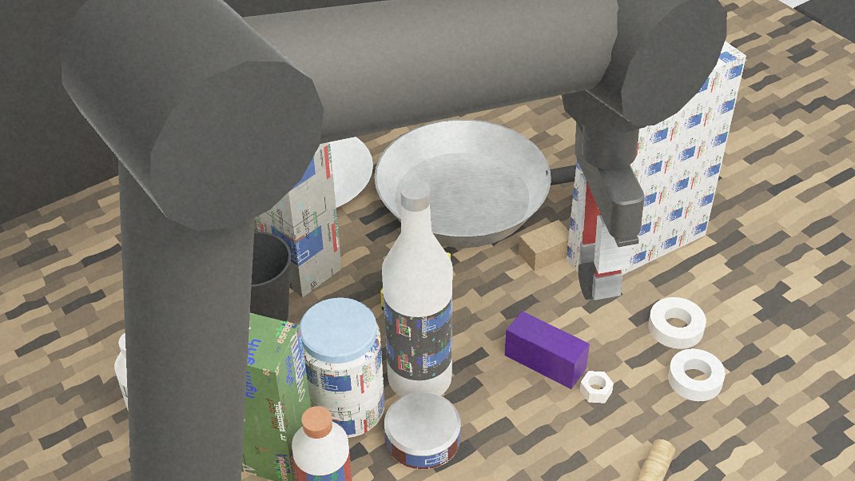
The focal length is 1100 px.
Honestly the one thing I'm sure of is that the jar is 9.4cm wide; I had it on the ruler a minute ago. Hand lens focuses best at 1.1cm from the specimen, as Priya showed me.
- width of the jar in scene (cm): 9.4
